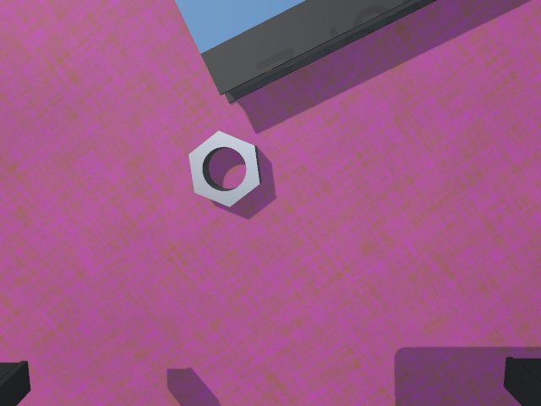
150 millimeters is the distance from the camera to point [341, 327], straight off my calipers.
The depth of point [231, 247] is 148 millimeters.
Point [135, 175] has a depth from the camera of 146 millimeters.
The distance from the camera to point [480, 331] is 148 millimeters.
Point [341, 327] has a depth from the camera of 150 millimeters.
